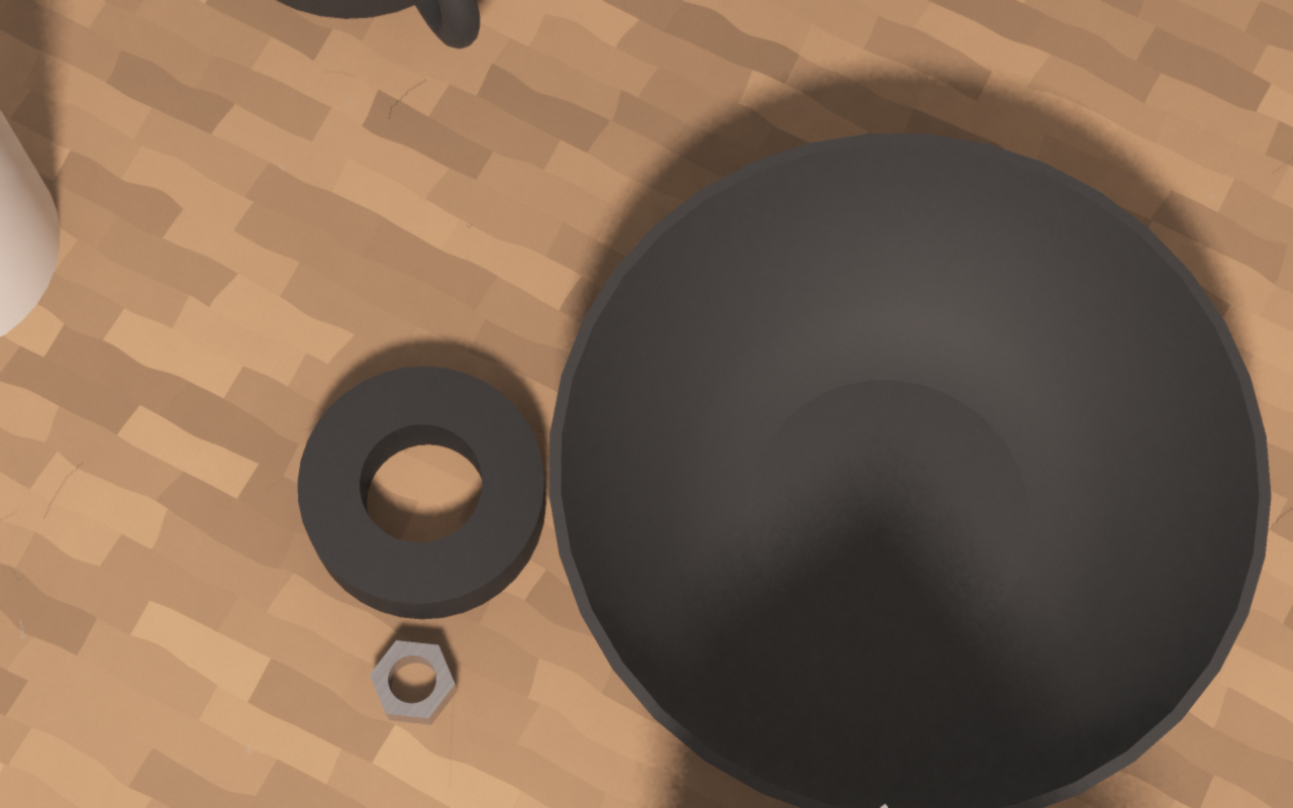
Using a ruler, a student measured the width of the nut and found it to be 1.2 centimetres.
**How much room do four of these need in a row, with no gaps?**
4.8 centimetres

